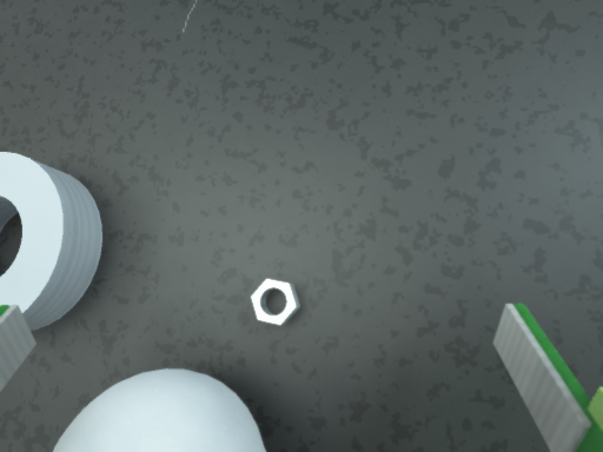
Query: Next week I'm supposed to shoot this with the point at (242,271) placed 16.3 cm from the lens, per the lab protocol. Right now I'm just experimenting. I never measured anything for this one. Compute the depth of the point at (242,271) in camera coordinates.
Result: 13.7 cm
